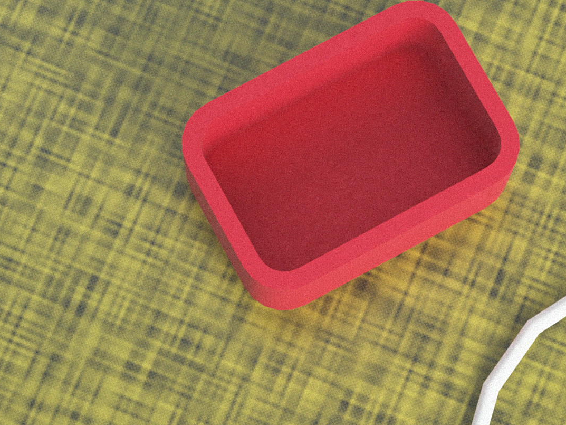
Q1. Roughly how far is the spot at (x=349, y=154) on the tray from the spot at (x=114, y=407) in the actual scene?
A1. 11.4 cm

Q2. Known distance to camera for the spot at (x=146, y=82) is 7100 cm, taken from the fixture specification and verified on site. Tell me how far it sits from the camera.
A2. About 76.2 cm, going by the photo. Is 7100 cm a typo?

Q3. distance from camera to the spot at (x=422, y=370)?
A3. 74.1 cm

